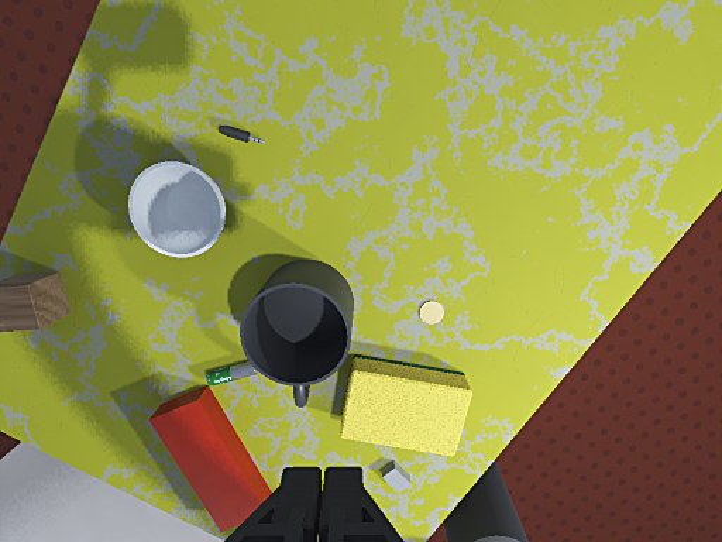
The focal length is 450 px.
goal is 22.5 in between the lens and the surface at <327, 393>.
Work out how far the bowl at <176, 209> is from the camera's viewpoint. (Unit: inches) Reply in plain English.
Estimated at 15.8 in.
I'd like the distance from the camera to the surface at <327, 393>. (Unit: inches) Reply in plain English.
It's roughly 17.8 in from the lens.
